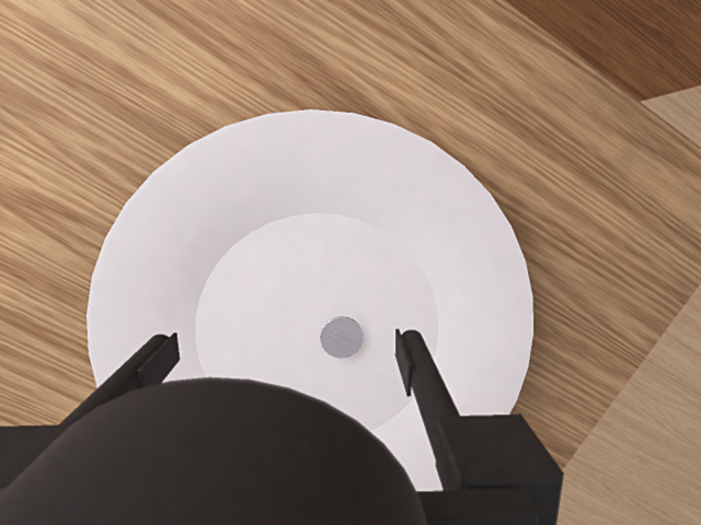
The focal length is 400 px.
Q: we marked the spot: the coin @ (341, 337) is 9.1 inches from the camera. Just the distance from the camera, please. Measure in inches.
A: 9.1 inches
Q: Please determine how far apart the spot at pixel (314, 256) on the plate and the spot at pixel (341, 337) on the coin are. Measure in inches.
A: 1.9 inches
